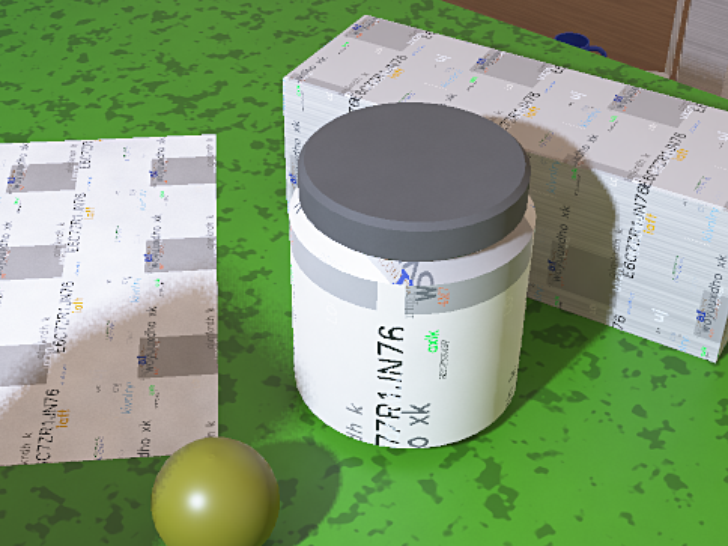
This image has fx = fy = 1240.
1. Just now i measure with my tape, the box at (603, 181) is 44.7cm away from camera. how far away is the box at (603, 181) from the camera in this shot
44.7cm
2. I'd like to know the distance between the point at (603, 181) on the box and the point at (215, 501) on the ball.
18.5cm
